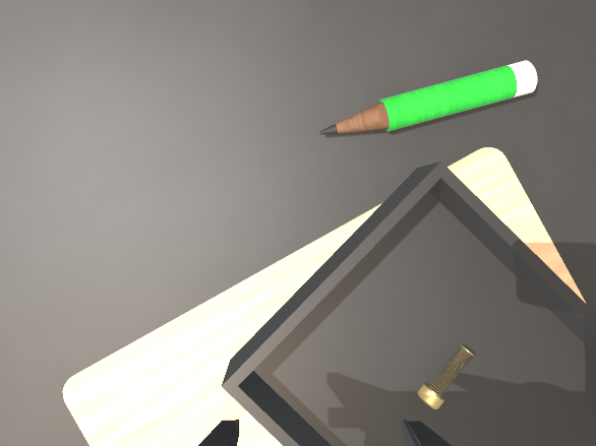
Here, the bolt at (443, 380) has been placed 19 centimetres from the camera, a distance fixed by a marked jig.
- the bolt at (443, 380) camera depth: 19 centimetres
